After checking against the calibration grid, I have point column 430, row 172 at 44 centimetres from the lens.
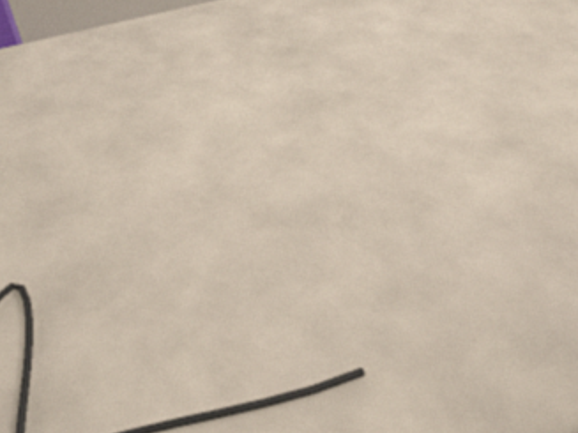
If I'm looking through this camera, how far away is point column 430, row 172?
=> 44 centimetres
